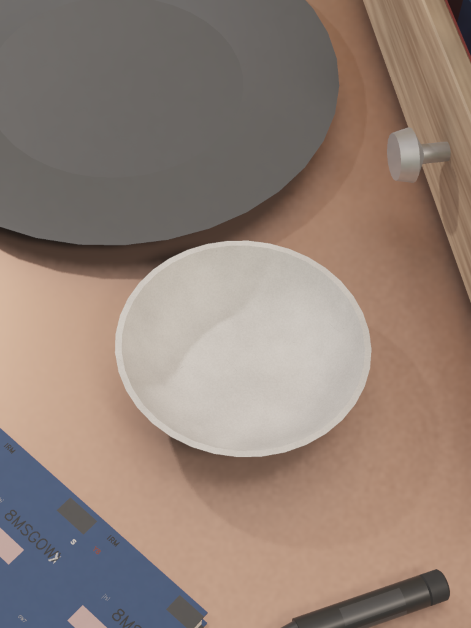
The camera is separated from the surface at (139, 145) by 59.5 cm.
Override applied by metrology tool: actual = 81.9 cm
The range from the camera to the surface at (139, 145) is 81.9 cm.
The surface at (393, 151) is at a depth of 74.5 cm.
